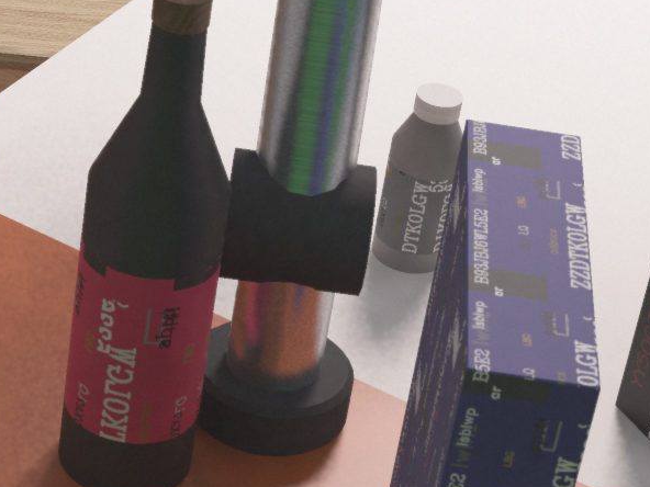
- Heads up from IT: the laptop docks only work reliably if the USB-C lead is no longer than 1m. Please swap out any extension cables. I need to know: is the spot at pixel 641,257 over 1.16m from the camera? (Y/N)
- Y
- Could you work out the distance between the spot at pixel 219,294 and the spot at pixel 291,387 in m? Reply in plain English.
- My estimate is 0.15m.
